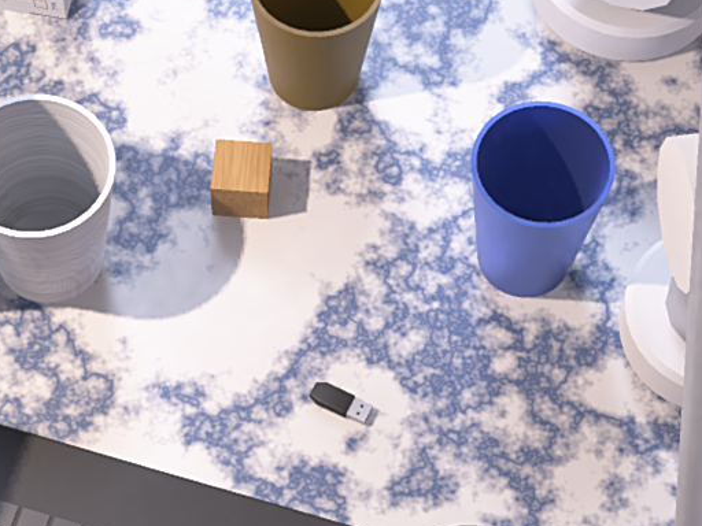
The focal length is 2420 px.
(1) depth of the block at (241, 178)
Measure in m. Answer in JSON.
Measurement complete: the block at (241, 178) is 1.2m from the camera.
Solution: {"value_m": 1.2}
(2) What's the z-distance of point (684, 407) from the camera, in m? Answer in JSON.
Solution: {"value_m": 1}
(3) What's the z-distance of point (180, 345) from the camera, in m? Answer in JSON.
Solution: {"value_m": 1.19}
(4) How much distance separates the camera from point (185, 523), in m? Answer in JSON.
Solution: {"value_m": 1.14}
